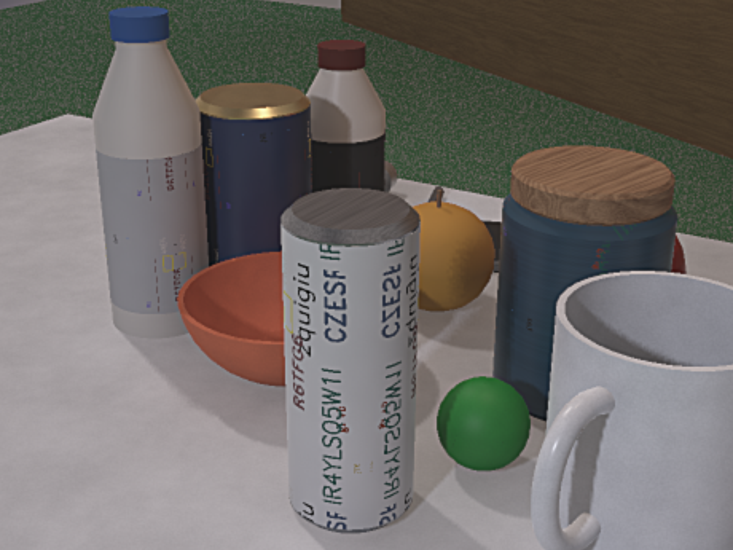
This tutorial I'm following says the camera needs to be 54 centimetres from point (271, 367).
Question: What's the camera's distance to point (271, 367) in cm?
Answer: 52

